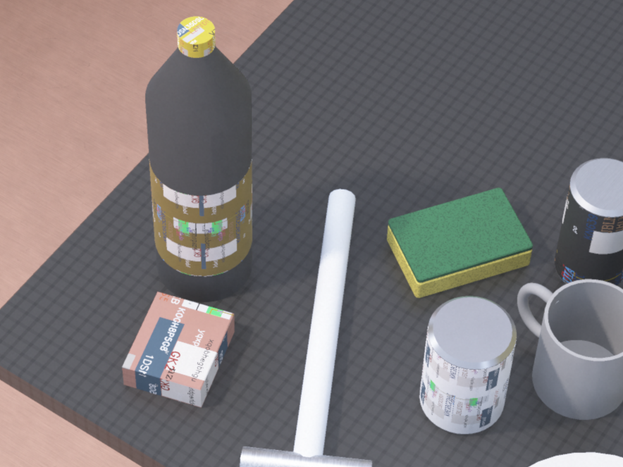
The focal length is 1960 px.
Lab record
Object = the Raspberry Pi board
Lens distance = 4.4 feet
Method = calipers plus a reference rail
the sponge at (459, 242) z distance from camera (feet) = 5.8
